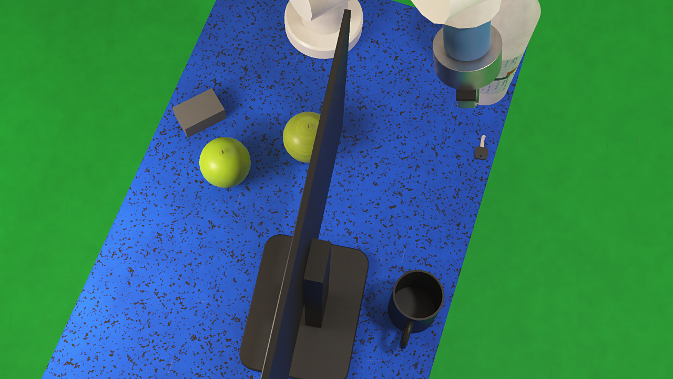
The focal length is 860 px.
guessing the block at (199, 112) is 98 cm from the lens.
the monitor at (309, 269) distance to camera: 108.2 cm
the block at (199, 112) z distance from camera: 142.9 cm
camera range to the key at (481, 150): 145 cm
